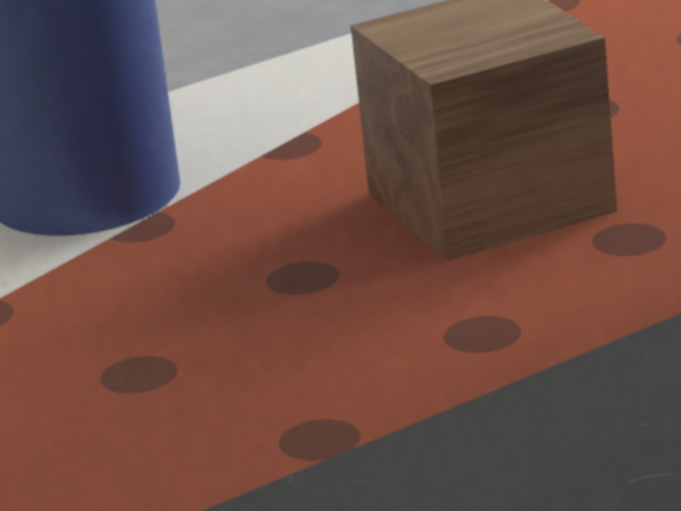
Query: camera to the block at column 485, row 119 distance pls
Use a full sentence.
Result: The camera is separated from the block at column 485, row 119 by 25.4 in.
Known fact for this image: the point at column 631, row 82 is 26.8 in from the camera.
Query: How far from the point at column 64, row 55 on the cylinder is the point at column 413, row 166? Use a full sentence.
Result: As the crow flies, the point at column 64, row 55 on the cylinder to the point at column 413, row 166 is 3 in.
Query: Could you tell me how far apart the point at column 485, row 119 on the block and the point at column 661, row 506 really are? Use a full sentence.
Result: The segment joining the point at column 485, row 119 on the block and the point at column 661, row 506 has a length of 4.9 in.
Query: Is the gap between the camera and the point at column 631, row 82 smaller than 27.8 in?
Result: yes
